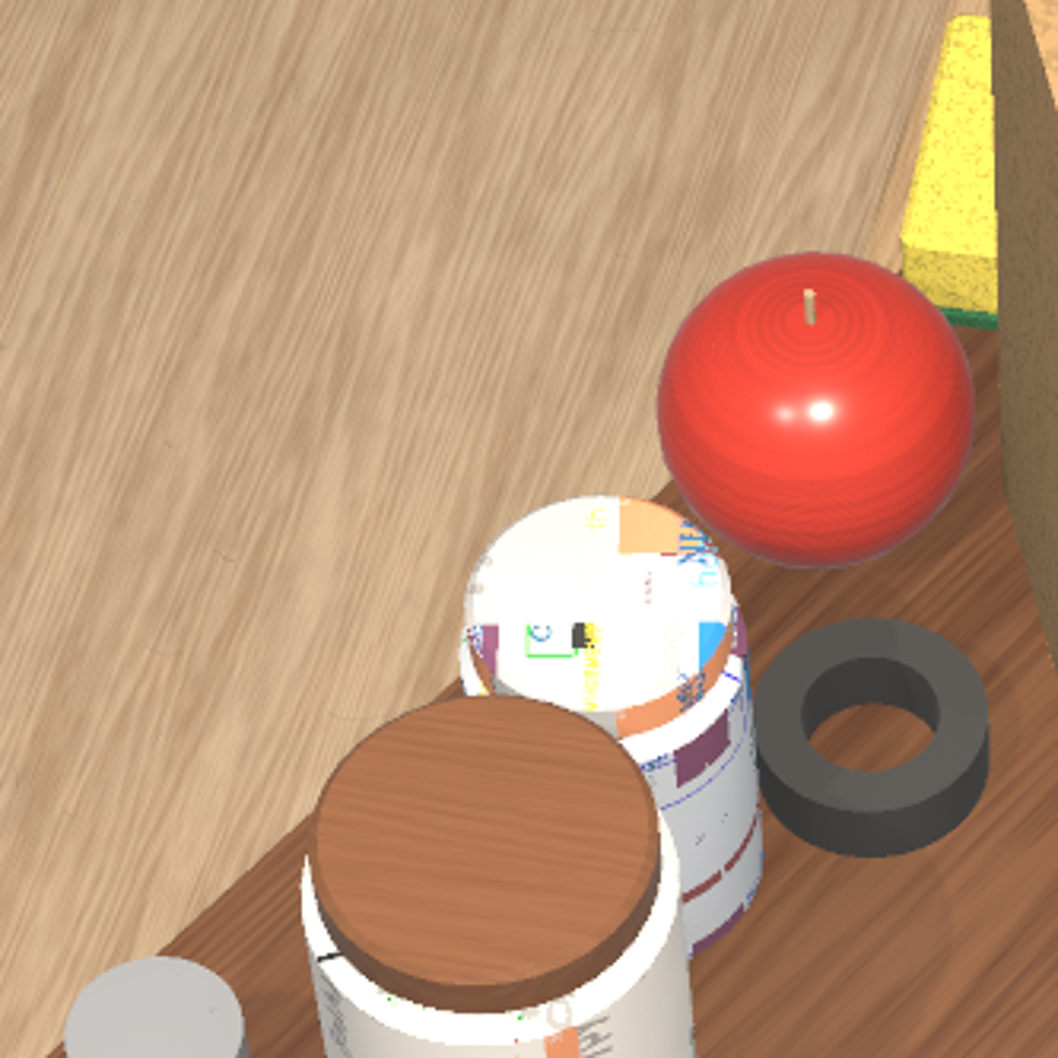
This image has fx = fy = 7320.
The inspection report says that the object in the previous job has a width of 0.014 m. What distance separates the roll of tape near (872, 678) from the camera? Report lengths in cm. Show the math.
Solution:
Real size ≈ 5.2 cm
Edge pixels: (758, 744), (986, 731)
Size in the image = √((986 - 758)² + (744 - 731)²) = 228 px
Distance = focal length × real size / size in the image = 7320 × 5.2 / 228 = 166.9 cm
